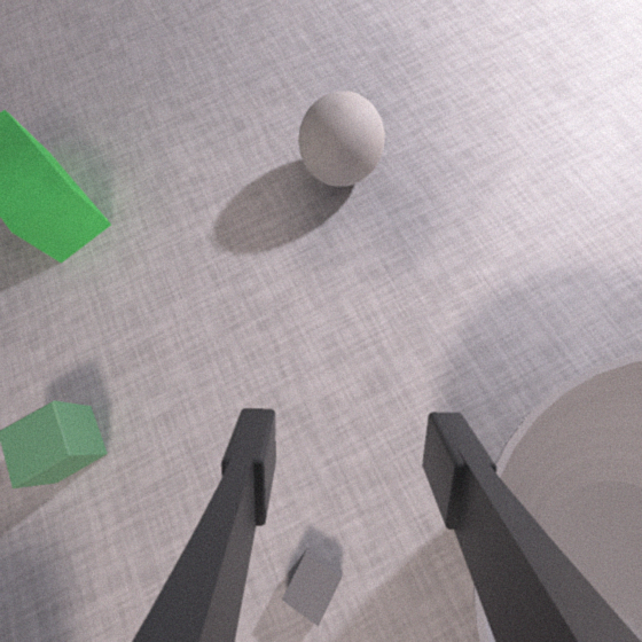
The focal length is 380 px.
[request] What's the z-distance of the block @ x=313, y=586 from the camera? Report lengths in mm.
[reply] Around 186 millimetres.
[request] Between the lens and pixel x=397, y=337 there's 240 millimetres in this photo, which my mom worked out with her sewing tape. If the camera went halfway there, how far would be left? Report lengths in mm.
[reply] It works out to 120 millimetres.
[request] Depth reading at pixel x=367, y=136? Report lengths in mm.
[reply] It's 232 millimetres away.
